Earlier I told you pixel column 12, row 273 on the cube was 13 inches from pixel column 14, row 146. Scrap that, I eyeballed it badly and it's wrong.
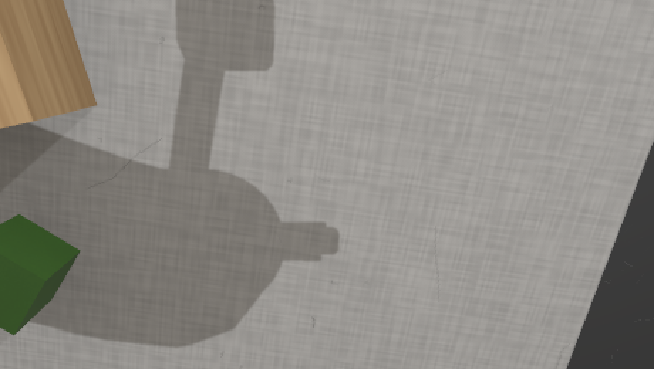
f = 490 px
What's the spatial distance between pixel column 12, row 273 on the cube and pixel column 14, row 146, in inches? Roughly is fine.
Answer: 2 inches
